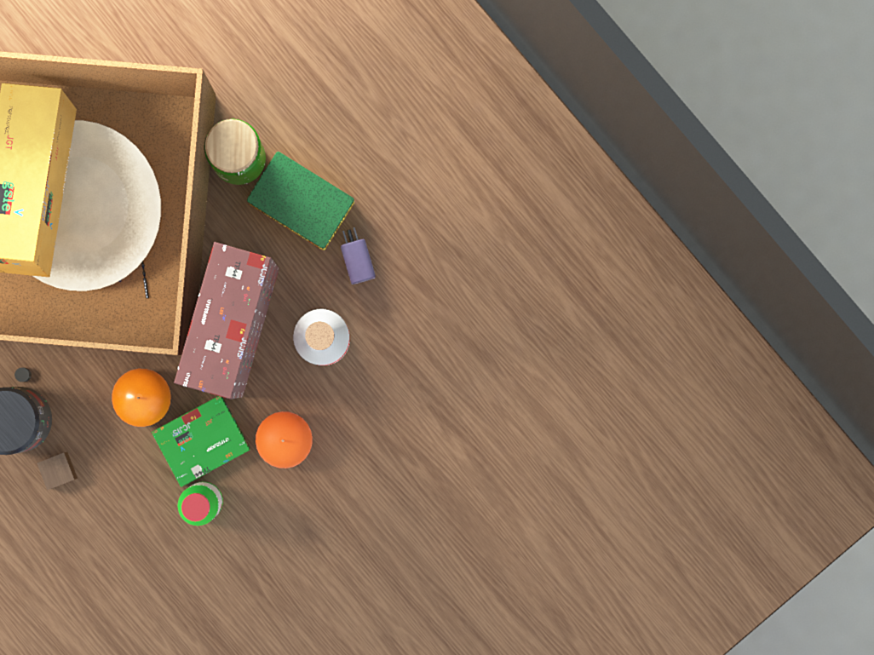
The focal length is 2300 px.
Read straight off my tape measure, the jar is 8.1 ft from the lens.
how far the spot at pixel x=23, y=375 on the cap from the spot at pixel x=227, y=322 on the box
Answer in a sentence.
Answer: A string stretched from the spot at pixel x=23, y=375 on the cap to the spot at pixel x=227, y=322 on the box would measure 1.1 ft.
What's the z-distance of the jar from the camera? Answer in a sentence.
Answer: The jar is at a depth of 8.1 ft.
